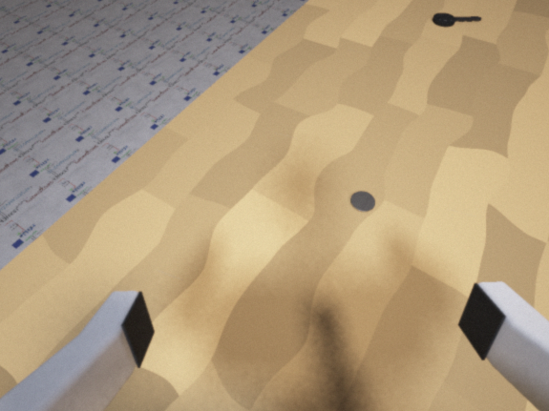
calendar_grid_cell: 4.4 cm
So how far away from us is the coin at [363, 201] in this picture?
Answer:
23.4 cm
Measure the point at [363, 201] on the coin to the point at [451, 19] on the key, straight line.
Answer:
30.4 cm
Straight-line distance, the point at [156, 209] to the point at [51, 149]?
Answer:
134.4 cm
